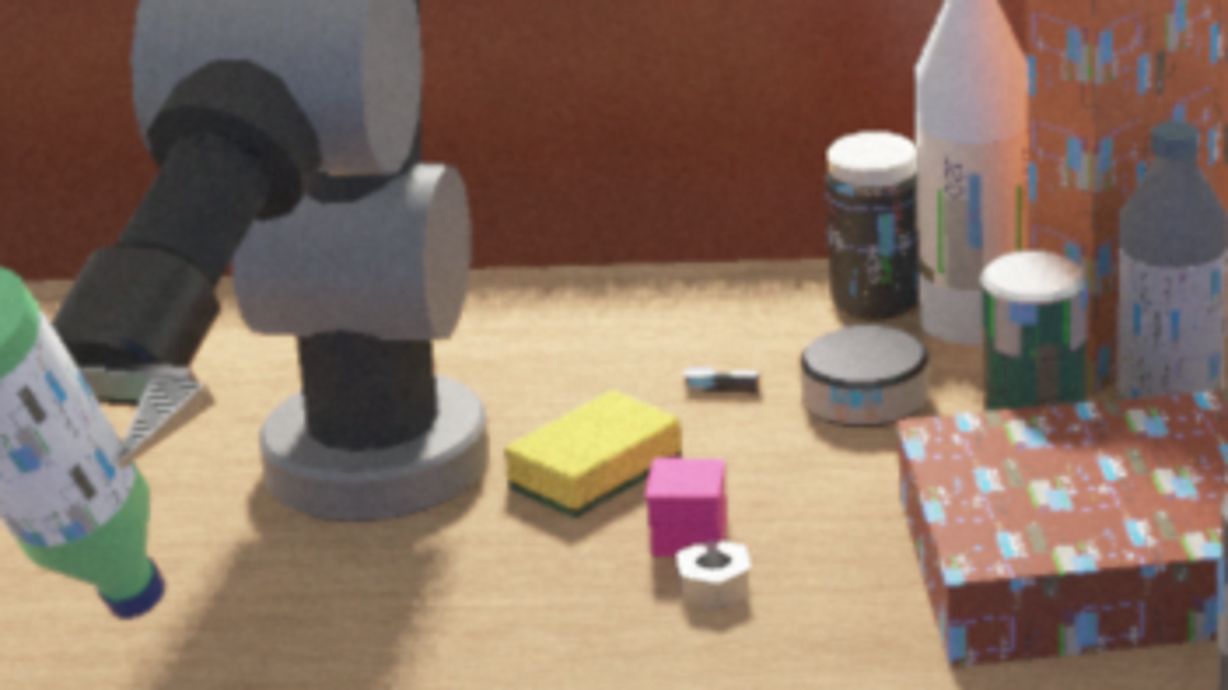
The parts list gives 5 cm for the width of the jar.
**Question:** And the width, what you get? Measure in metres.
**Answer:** 0.05 m

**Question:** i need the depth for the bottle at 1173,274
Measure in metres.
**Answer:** about 1.52 m

